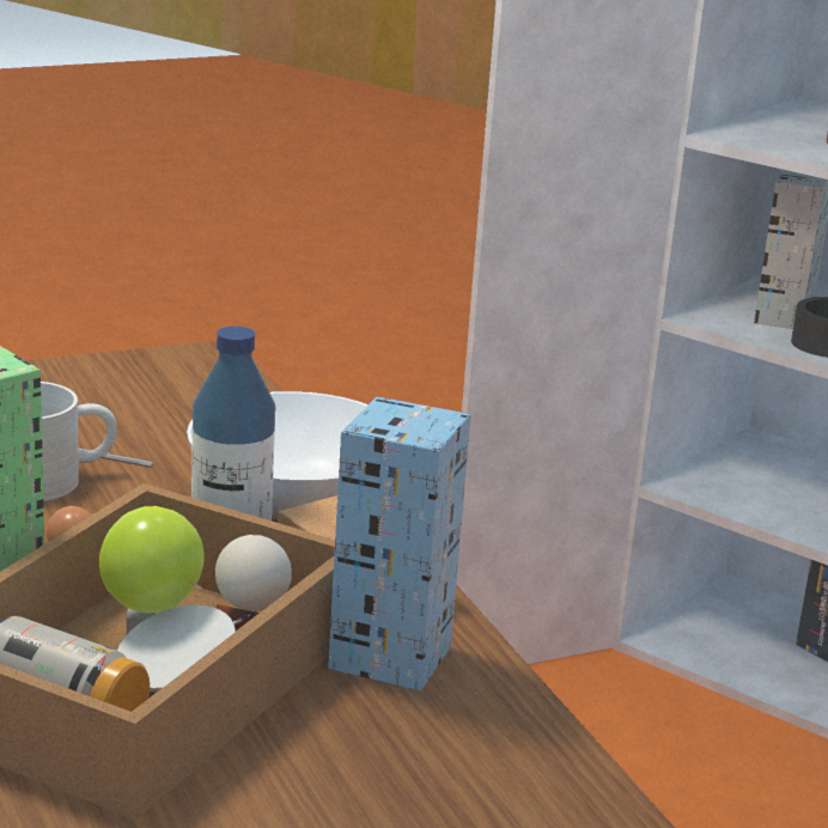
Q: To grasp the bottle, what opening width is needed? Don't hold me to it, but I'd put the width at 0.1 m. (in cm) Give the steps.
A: Depth ≈ 151.4 cm
Endpoints: (192, 421), (274, 423)
Size in the image = √((274 - 192)² + (423 - 421)²) = 82 px
Focal length ≈ 1920 px
True size = depth · size in the image / focal length = 151.4 · 82 / 1920 = 6.5 cm
